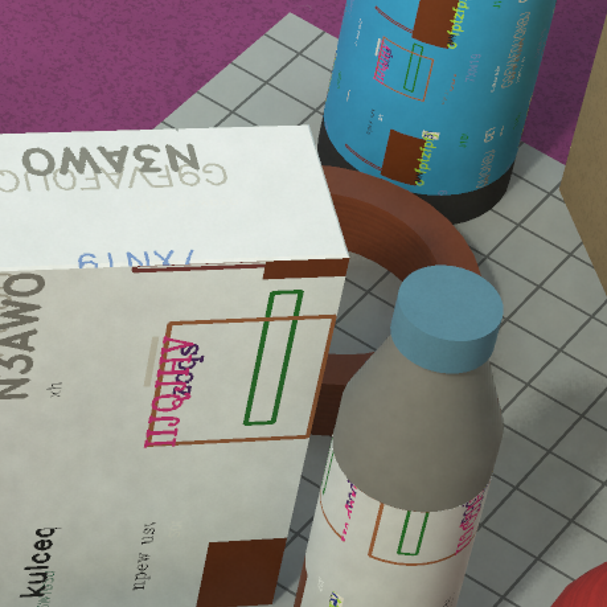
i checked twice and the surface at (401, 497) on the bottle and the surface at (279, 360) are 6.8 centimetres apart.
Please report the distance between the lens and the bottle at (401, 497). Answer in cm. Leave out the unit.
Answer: 137.4
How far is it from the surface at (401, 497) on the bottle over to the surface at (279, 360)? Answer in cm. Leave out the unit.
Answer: 6.8
